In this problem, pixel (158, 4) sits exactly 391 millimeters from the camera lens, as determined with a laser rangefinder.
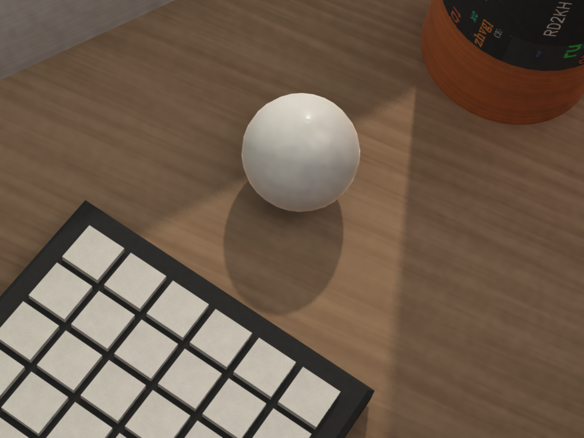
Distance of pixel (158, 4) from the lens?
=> 391 millimeters
